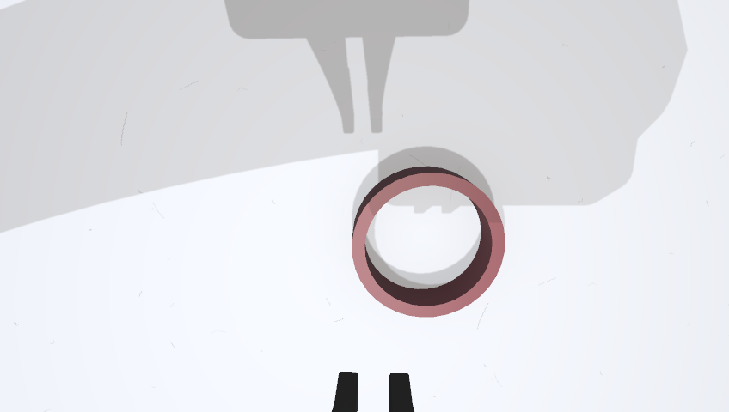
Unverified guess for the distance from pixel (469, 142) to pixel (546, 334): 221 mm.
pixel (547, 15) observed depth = 239 mm
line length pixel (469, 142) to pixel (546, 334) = 146 mm
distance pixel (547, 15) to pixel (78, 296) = 345 mm
